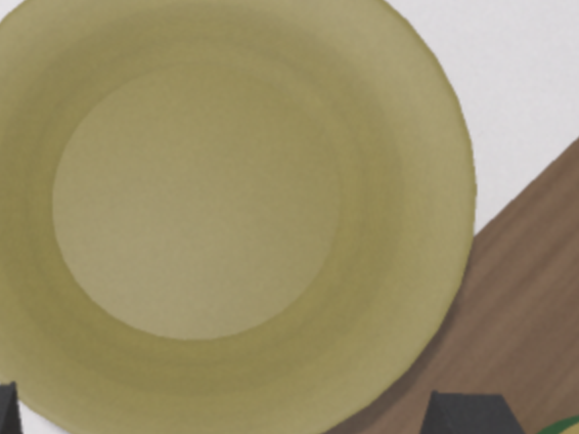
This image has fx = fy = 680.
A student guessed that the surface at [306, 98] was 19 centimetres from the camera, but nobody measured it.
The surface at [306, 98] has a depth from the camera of 24.6 centimetres.
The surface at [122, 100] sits 24.1 centimetres from the camera.
